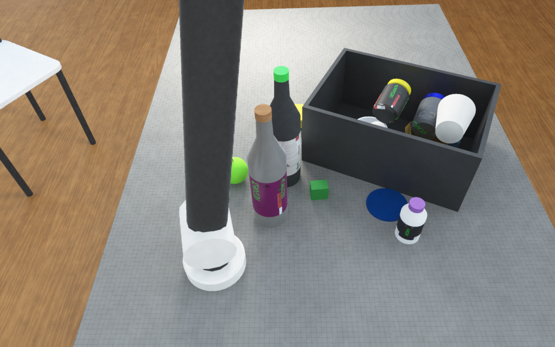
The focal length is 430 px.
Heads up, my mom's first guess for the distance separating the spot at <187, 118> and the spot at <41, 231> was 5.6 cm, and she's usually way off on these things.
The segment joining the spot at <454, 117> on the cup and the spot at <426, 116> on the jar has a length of 9.7 cm.
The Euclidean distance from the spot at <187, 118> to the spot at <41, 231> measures 152.8 cm.
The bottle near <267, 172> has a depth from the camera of 80.7 cm.
